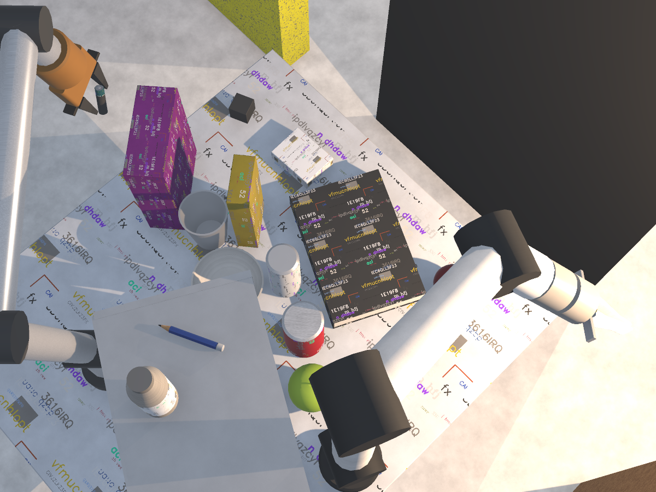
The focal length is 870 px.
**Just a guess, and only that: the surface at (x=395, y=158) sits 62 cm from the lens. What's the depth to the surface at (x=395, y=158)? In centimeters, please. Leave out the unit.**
240.1

